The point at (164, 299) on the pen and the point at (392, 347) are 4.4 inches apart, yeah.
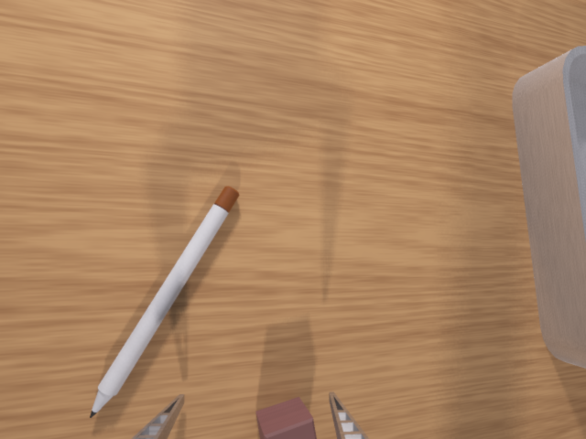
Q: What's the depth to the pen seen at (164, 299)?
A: The camera is 4.8 inches from the pen seen at (164, 299).
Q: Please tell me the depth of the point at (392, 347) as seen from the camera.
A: The depth is 6.2 inches.
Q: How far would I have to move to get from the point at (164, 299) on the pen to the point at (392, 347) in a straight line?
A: No need to estimate: it's 4.4 inches.
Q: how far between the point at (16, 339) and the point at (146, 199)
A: Straight line: 2.7 inches.
